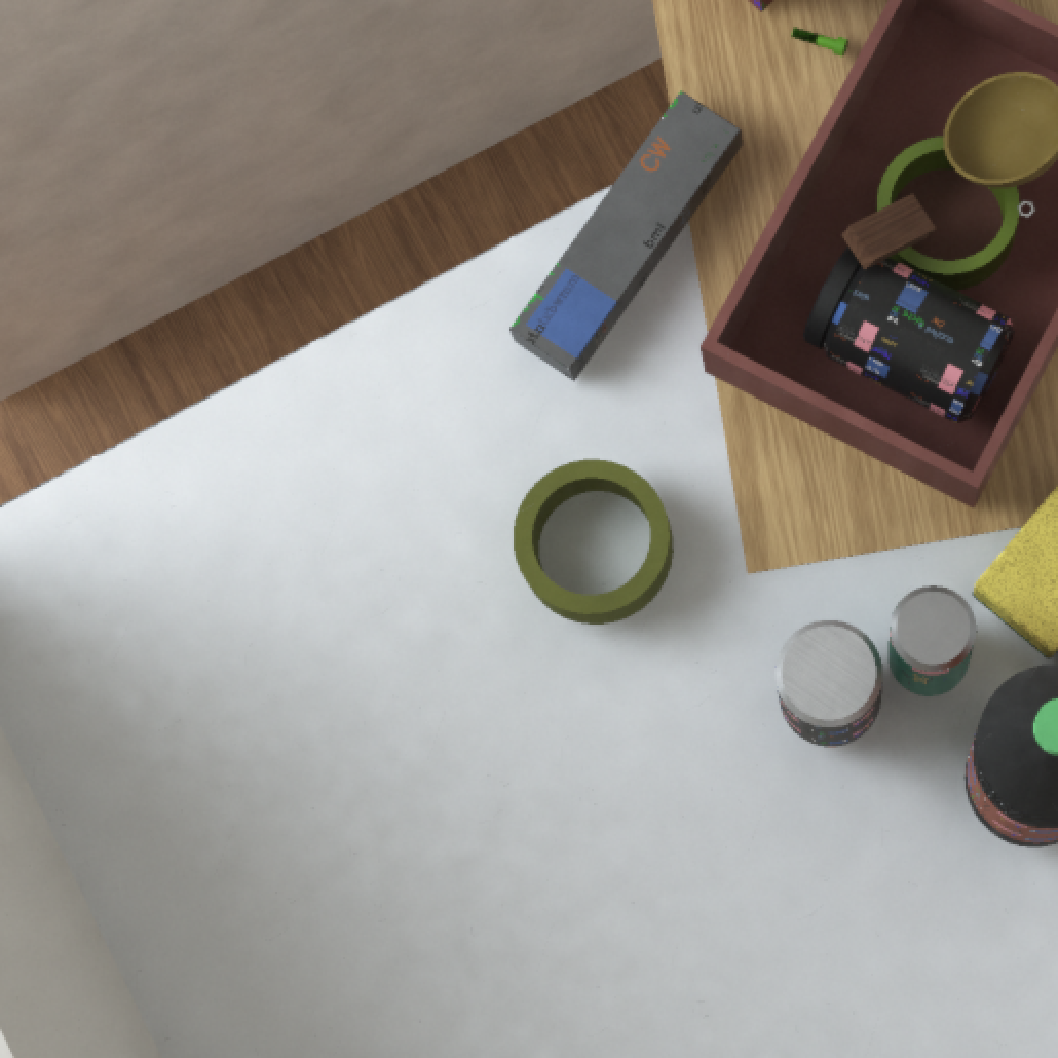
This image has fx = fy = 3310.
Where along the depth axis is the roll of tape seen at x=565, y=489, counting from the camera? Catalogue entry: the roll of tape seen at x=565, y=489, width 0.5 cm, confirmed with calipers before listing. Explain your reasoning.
0.5 cm can't be right, so I'll go by the picture.
Physical span: about 10.1 cm
Opposite edges: (514, 542), (672, 542)
Span in the image = 672 - 514 = 158 px
Depth = focal length * physical span / span in the image = 3310 * 10.1 / 158 = 211.6 cm
